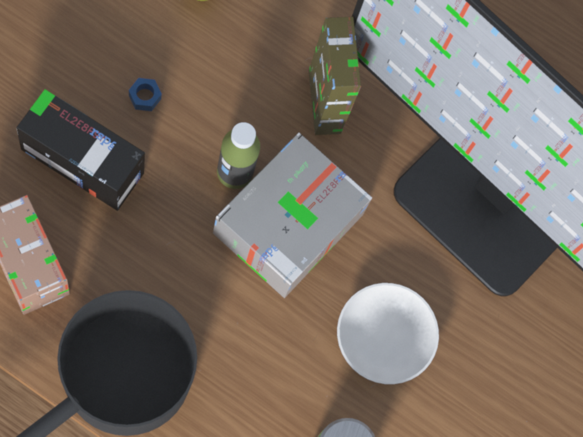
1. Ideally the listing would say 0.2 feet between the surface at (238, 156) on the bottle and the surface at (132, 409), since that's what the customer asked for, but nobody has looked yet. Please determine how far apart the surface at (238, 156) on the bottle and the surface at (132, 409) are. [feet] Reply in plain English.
I get 1.1 feet.
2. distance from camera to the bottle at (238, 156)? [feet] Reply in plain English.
Roughly 6.1 feet.
